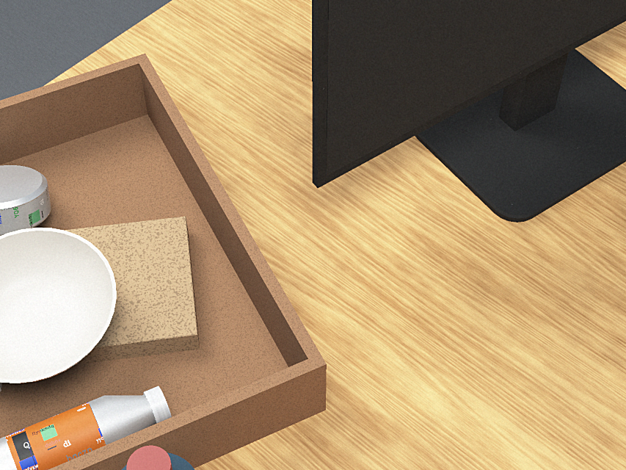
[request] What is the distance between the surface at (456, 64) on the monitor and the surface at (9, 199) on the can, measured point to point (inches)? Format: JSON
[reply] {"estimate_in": 16.5}
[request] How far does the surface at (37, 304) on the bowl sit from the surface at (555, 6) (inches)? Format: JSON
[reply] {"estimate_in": 20.8}
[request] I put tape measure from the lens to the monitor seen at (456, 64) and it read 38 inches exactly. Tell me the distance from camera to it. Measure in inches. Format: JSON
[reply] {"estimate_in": 38}
